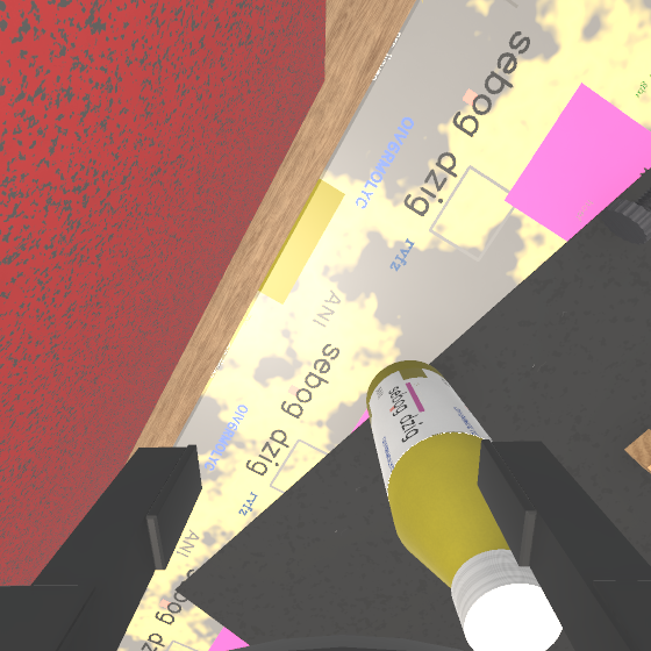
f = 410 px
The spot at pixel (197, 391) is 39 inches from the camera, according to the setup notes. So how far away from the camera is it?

The camera is 39 inches from the spot at pixel (197, 391).

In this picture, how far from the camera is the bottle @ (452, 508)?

The depth is 5 inches.

